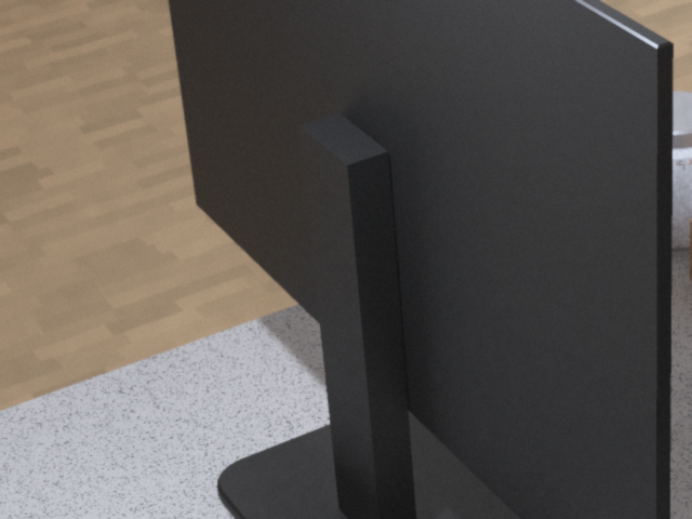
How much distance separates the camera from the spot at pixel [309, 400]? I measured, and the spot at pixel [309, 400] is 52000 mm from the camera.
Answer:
About 1376 mm, going by the photo. Is 52000 mm a typo?
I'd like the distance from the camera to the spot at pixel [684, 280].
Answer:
1465 mm
